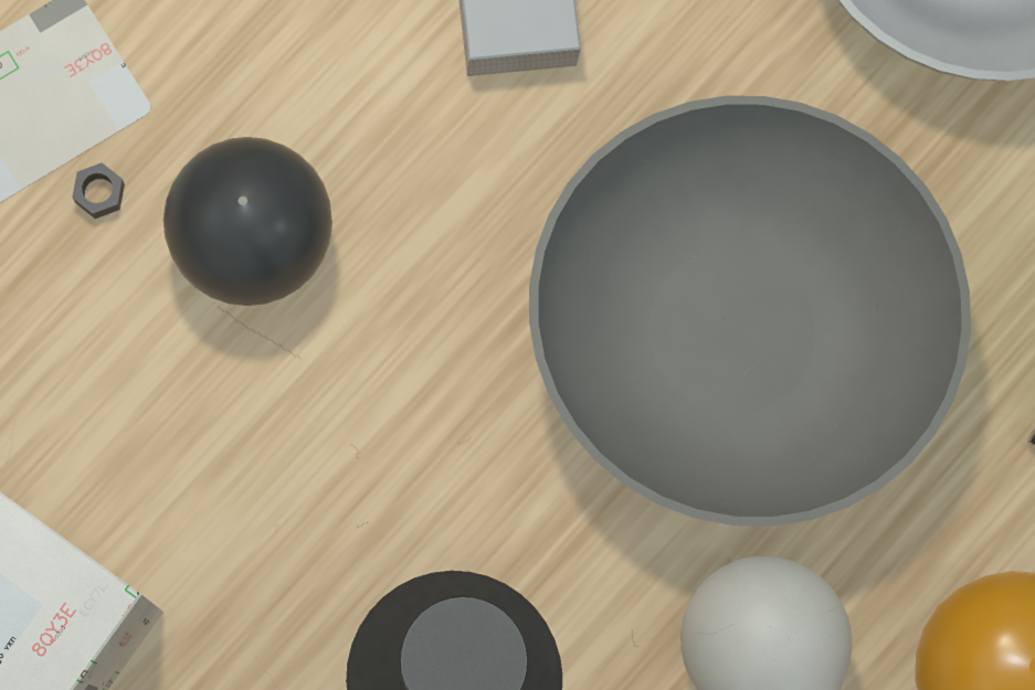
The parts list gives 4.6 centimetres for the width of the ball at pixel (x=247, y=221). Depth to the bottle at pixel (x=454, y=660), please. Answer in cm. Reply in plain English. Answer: The depth of the bottle at pixel (x=454, y=660) is 47.3 centimetres.
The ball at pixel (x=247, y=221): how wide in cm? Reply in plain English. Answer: The width of the ball at pixel (x=247, y=221) is 4.6 centimetres.
